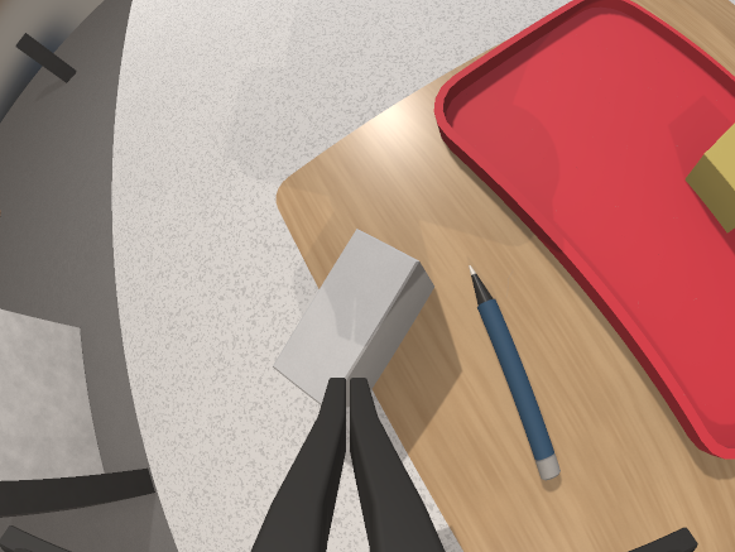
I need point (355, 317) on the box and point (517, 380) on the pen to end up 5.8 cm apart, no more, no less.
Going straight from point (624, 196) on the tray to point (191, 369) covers 24.9 cm.
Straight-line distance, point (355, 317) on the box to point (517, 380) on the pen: 7 cm.
